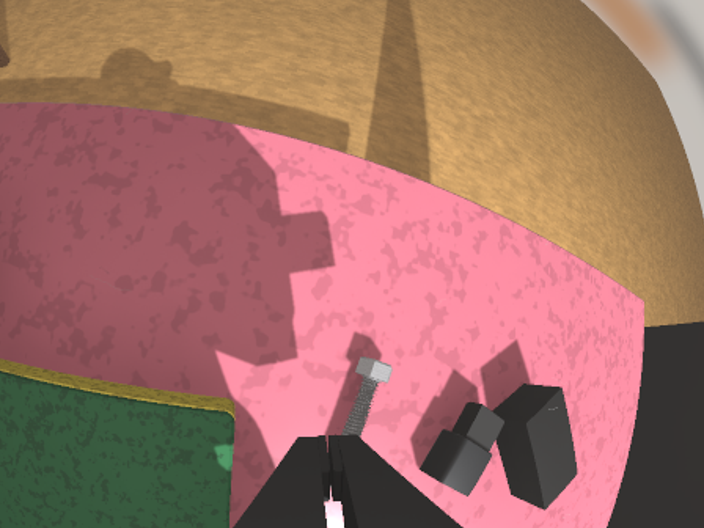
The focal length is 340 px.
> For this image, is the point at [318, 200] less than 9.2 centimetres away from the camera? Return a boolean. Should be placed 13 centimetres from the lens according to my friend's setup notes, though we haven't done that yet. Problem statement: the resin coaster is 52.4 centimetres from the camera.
False
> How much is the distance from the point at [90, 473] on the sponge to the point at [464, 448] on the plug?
Around 13.2 centimetres
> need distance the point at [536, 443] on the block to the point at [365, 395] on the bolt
Around 8.3 centimetres
